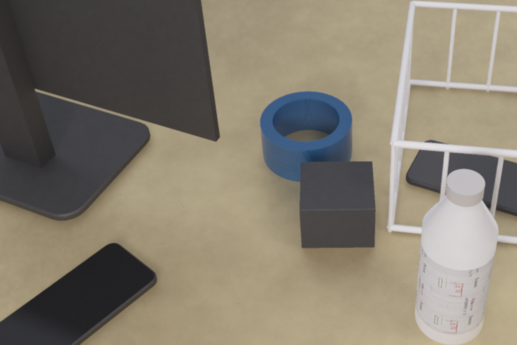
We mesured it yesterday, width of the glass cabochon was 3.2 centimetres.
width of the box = 7.3 centimetres
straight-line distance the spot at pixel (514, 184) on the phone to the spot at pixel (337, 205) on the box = 21.2 centimetres
